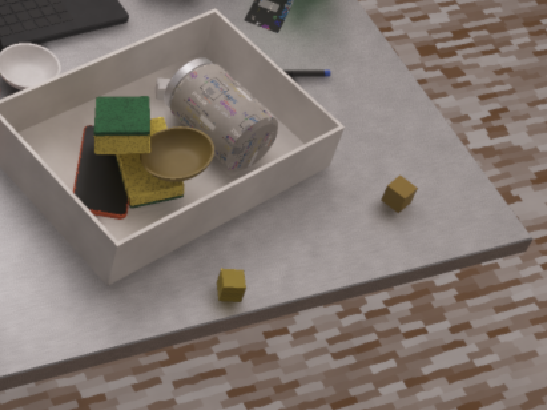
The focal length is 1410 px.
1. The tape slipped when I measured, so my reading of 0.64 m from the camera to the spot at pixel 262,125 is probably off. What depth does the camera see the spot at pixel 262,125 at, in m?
1.78 m
